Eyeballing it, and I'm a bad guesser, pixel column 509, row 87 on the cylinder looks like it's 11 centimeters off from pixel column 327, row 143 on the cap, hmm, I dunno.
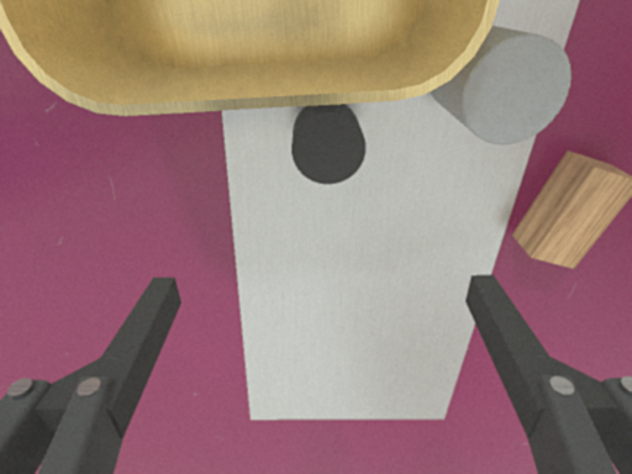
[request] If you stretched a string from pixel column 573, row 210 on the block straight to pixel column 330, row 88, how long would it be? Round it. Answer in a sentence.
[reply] The distance from pixel column 573, row 210 on the block to pixel column 330, row 88 is 19 centimeters.
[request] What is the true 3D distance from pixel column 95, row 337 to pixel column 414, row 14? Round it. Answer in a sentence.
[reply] Between pixel column 95, row 337 and pixel column 414, row 14, the distance is 35 centimeters.
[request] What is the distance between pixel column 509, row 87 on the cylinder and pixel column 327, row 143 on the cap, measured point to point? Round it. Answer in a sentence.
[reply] Going straight from pixel column 509, row 87 on the cylinder to pixel column 327, row 143 on the cap covers 9 centimeters.
